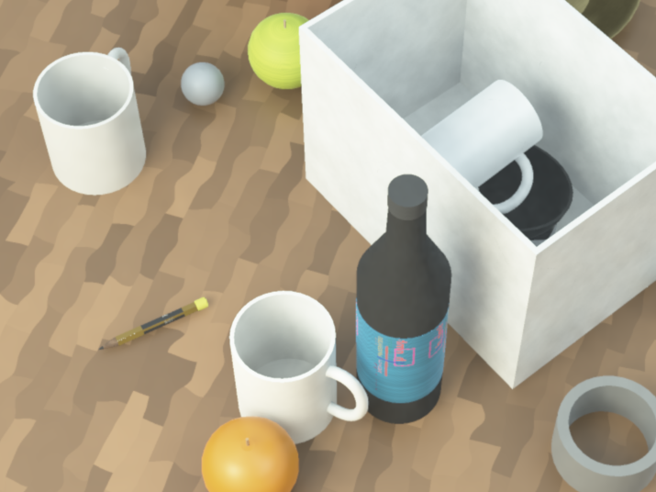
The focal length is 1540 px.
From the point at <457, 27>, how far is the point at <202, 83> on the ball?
0.26 m
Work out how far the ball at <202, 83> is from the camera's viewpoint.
1.53 m
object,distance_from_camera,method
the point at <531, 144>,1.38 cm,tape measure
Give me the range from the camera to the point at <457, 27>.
1.49 m
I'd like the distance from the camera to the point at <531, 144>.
I think there's been a mix-up: it looks like 1.38 m, not 1.38 cm.
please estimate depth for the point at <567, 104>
1.42 m
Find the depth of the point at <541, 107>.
1.46 m
